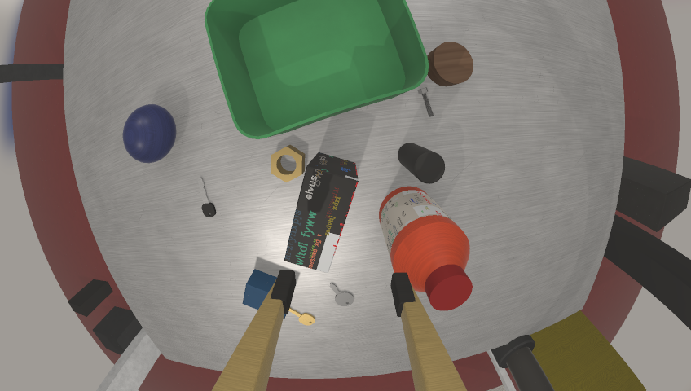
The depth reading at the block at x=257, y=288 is 268 mm.
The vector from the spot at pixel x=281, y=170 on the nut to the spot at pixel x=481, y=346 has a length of 456 mm.
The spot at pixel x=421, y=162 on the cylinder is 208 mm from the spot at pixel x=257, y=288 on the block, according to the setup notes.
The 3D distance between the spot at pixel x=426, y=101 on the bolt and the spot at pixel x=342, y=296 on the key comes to 233 mm.
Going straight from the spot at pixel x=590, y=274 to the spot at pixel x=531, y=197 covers 281 mm.
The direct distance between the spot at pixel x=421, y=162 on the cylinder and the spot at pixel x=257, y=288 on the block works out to 208 mm.
